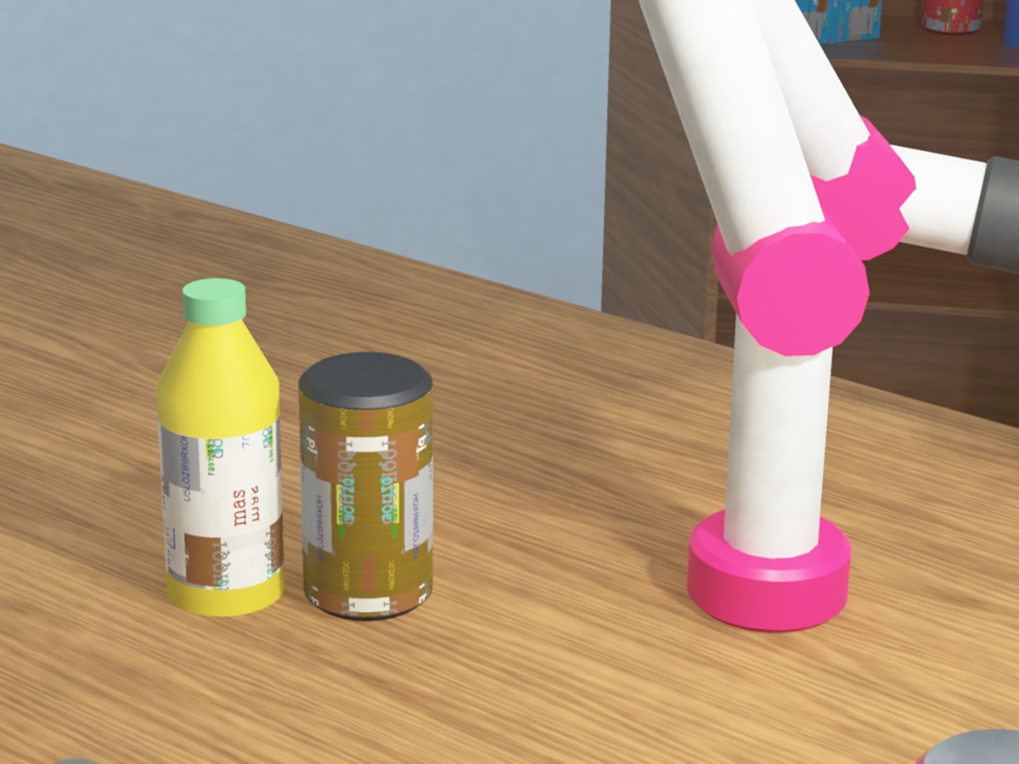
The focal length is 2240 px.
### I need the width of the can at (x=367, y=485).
2.6 inches

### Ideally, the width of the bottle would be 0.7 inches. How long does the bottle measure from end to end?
6.7 inches

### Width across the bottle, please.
2.3 inches

